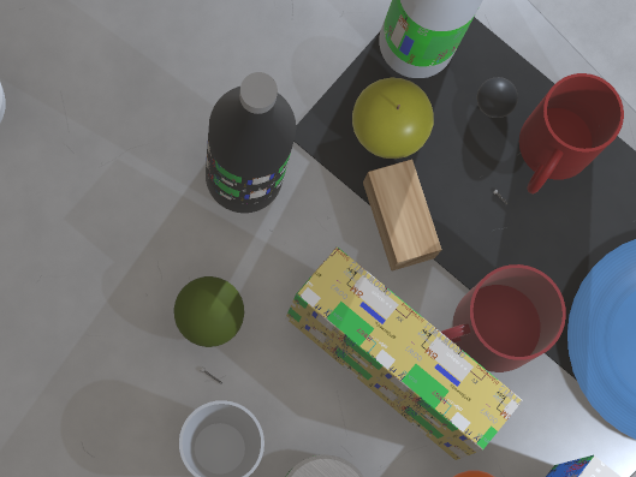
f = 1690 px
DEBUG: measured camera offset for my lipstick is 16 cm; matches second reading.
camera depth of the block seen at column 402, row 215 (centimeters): 161
